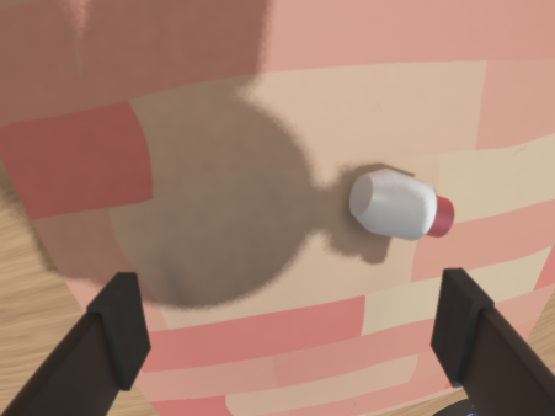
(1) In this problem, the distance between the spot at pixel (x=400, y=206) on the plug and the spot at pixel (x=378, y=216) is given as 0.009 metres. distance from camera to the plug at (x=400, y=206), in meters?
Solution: 0.138
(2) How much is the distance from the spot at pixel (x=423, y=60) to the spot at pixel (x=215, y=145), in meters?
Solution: 0.084
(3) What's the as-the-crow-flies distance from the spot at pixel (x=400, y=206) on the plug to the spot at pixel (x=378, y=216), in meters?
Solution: 0.009
